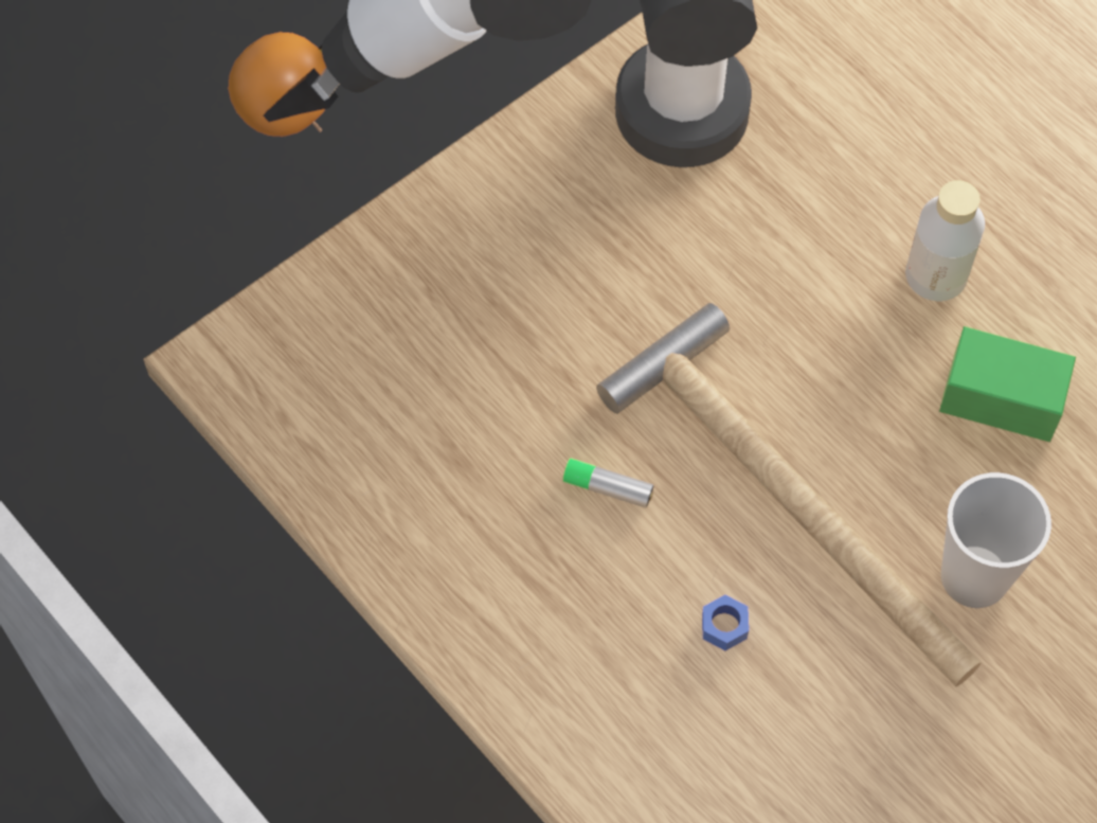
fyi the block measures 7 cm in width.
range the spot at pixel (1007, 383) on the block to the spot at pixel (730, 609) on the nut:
21 cm
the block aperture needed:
7 cm
